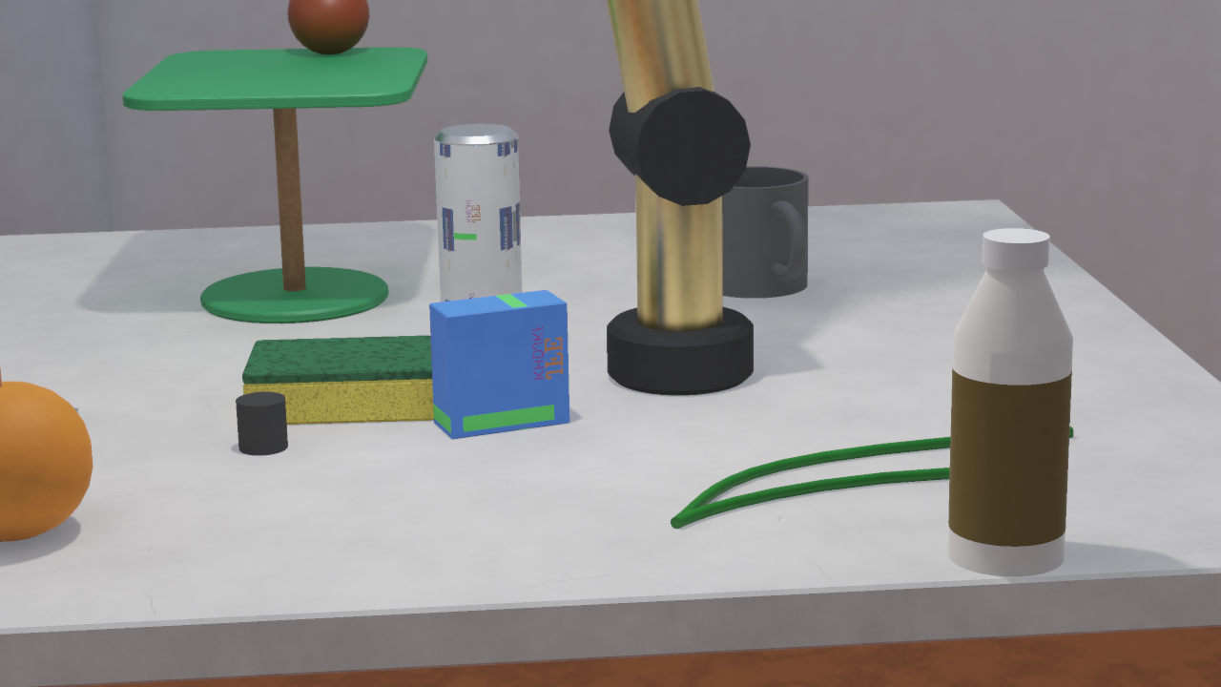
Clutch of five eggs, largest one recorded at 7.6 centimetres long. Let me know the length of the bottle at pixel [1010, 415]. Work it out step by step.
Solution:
Distance from the camera ~ 103.6 cm
Opposite edges: (1006, 575), (1016, 228)
Size in pixels = sqrt((1016 - 1006)**2 + (575 - 228)**2) = 347 px
Focal length ~ 2250 px
Real size = distance from the camera * size in pixels / focal length = 103.6 * 347 / 2250 = 16.0 cm
